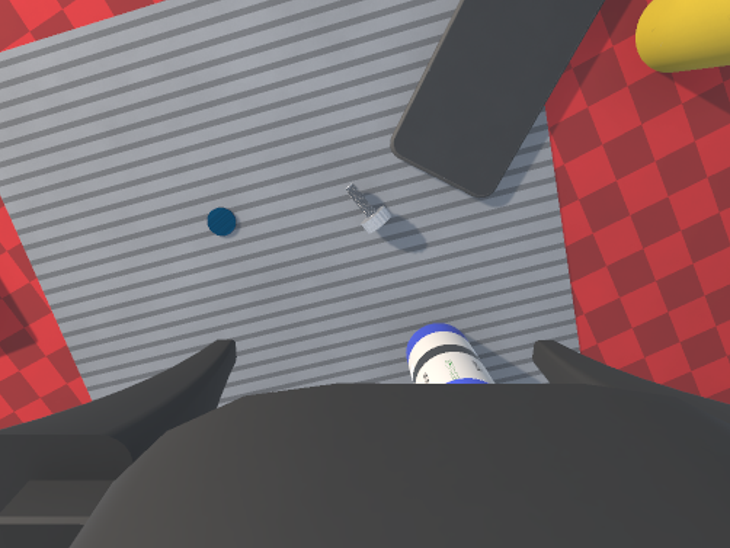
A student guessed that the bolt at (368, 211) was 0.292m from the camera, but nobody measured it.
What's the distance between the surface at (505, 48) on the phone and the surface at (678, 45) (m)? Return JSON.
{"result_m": 0.088}
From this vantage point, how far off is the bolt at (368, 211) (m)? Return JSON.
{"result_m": 0.273}
